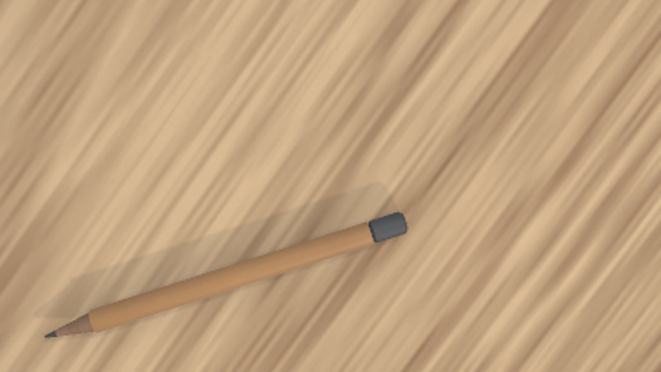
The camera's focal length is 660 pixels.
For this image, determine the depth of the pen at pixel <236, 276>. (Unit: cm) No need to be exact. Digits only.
20
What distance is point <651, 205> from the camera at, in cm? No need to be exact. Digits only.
22
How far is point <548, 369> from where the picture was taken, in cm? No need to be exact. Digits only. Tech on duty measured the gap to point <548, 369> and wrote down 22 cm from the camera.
22
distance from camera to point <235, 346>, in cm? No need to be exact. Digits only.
21
